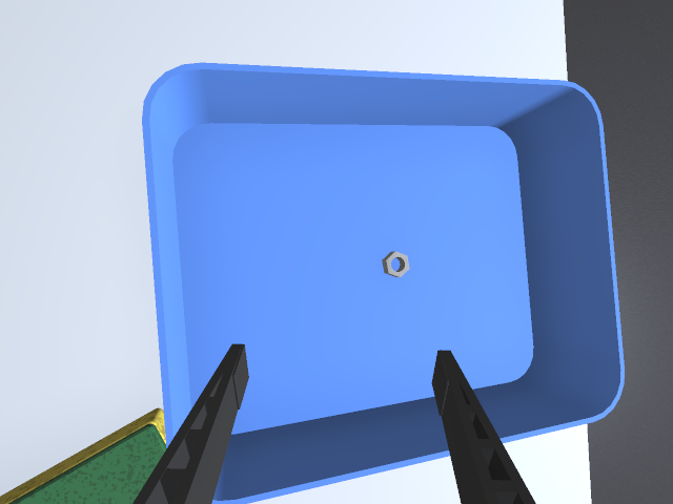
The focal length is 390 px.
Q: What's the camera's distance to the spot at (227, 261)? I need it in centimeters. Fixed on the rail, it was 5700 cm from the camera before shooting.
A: About 25 cm, going by the photo. Is 5700 cm a typo?
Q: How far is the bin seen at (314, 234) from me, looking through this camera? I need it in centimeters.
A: 27 cm
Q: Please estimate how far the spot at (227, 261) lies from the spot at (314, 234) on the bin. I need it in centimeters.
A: 6 cm
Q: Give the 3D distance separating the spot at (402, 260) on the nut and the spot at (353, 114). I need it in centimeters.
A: 10 cm
